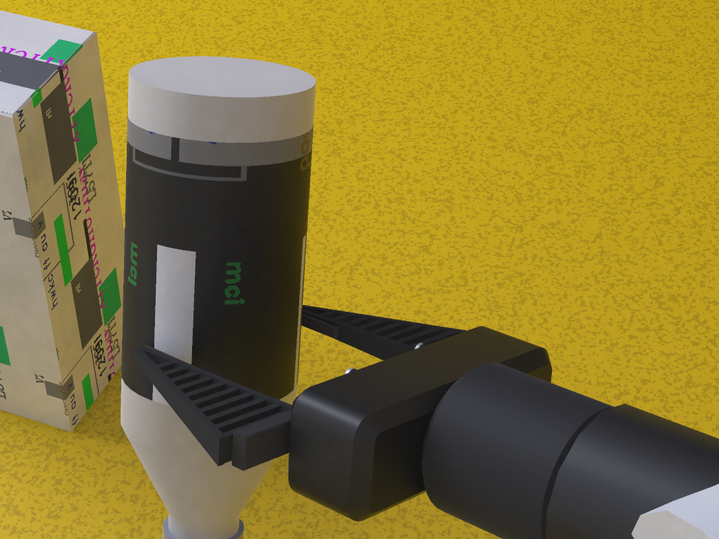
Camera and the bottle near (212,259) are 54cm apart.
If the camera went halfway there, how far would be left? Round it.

27cm.

